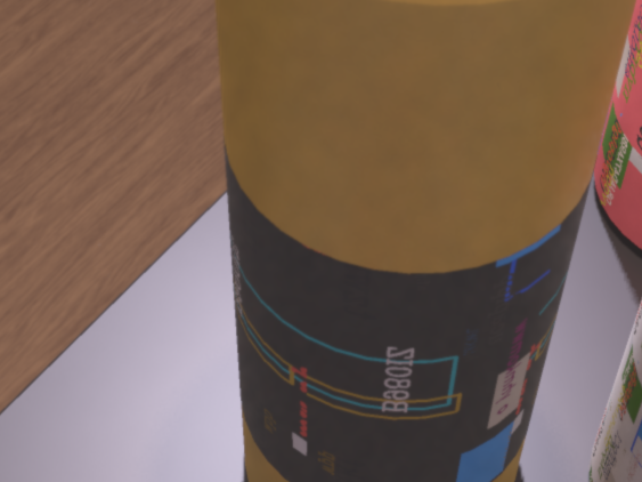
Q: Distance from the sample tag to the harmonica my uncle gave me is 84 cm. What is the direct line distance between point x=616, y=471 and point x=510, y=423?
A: 4.9 cm
